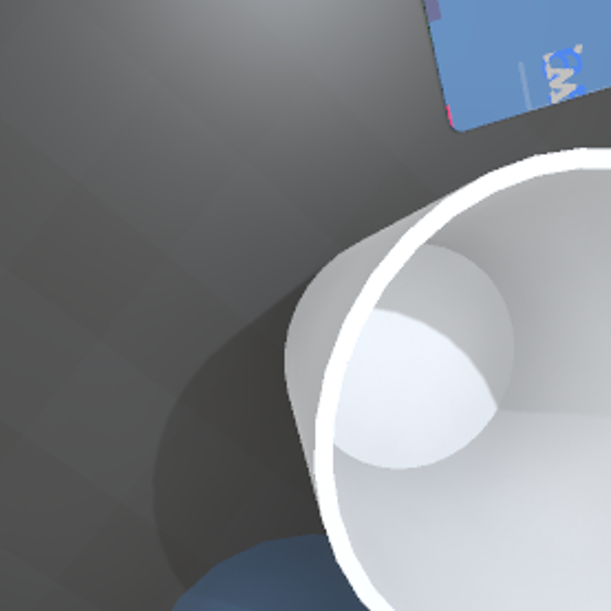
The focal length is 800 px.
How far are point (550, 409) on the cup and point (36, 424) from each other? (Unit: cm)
Roughly 12.5 centimeters
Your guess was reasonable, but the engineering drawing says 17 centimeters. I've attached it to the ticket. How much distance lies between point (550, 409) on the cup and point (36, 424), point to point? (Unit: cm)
17 centimeters
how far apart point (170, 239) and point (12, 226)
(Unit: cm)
Roughly 4.8 centimeters
